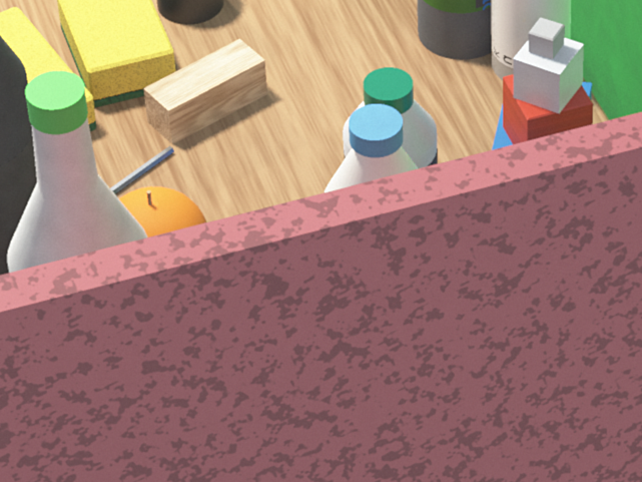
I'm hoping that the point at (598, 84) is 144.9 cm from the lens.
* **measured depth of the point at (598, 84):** 261.1 cm
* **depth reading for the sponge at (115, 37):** 192.5 cm
